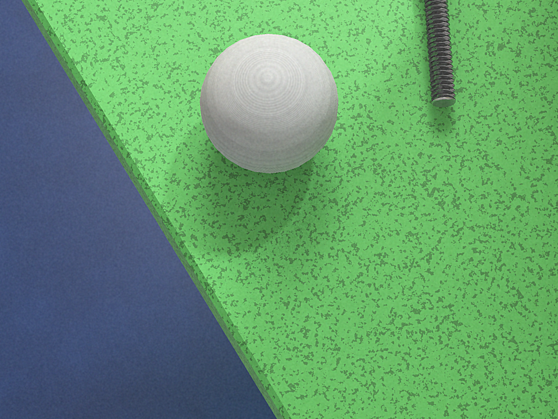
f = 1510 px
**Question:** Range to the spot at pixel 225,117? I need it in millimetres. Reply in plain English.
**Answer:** The z-distance from the camera to the spot at pixel 225,117 is 450 millimetres.

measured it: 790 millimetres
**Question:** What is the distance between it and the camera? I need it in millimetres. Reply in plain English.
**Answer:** In camera coordinates, the spot at pixel 225,117 has a depth of 790 millimetres.

